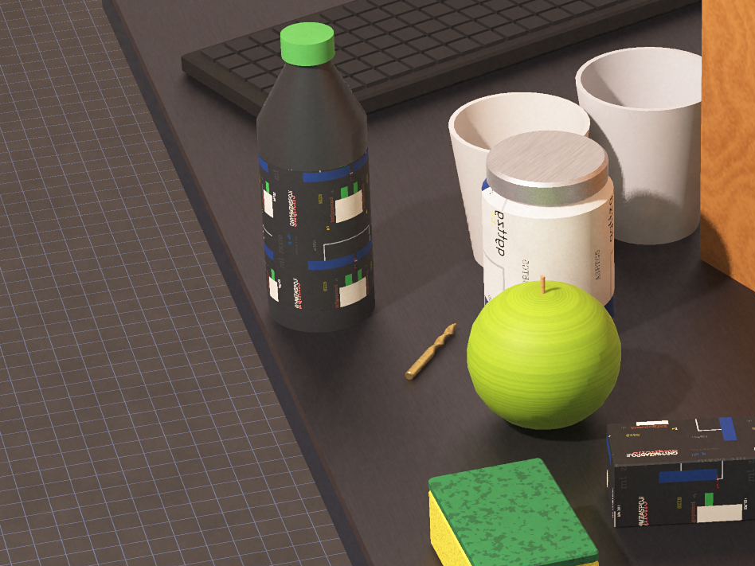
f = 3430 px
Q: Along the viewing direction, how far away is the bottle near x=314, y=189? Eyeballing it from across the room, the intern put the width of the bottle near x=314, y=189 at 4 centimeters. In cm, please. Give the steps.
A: Actual size ≈ 6.2 cm
Opposite edges: (260, 180), (369, 174)
Size in pixels = √((369 − 260)² + (180 − 174)²) = 109 px
Distance from the camera = focal length × actual size / size in pixels = 3430 × 6.2 / 109 = 195.1 cm
